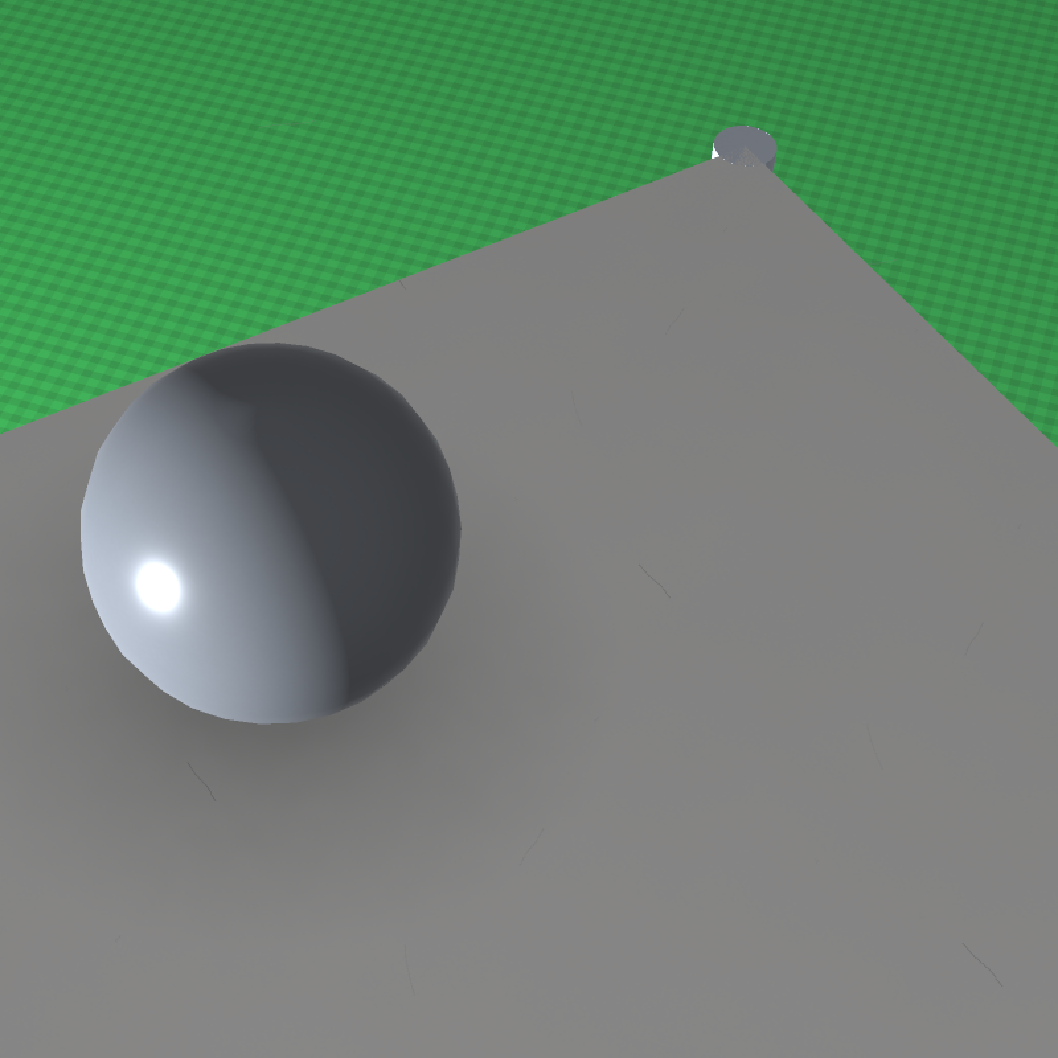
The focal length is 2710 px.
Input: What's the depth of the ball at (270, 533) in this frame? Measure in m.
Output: 0.442m
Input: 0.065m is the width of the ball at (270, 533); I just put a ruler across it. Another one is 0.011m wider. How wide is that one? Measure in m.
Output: 0.076m
